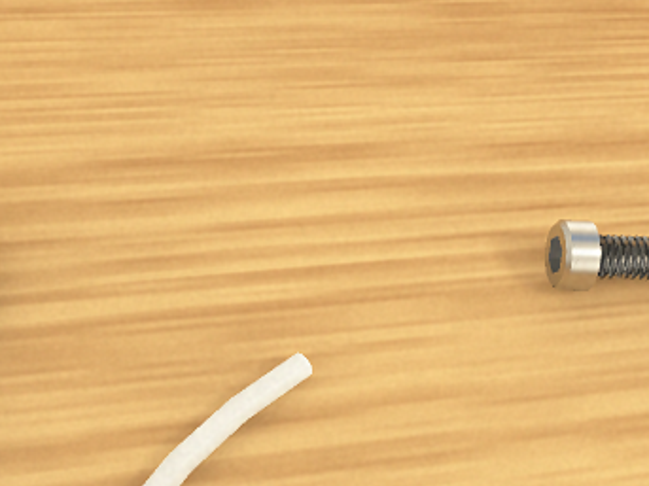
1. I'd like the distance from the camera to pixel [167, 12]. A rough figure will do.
About 33 cm.
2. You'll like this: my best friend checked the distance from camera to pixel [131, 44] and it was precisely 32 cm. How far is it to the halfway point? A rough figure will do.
16 cm.
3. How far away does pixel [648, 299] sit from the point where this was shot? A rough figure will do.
About 28 cm.
